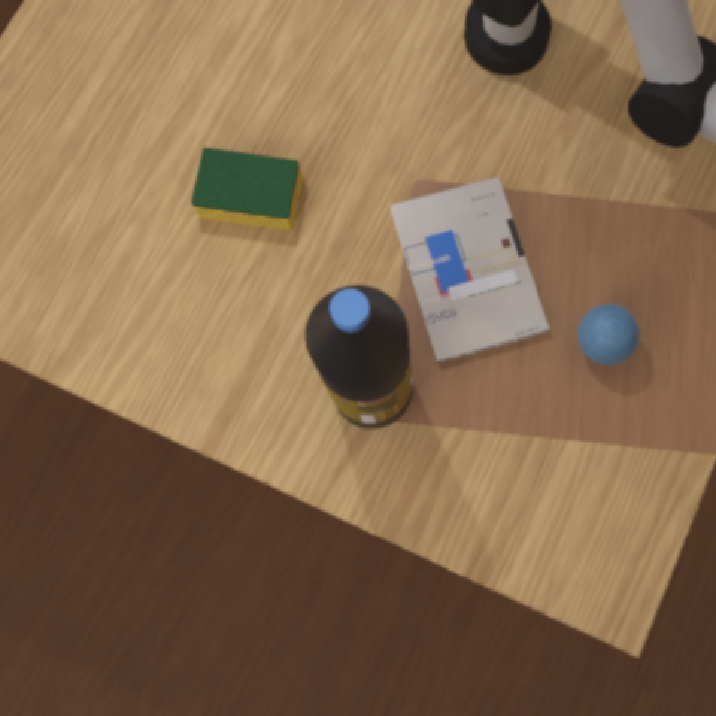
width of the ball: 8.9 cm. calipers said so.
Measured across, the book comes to 17.9 cm.
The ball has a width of 8.9 cm.
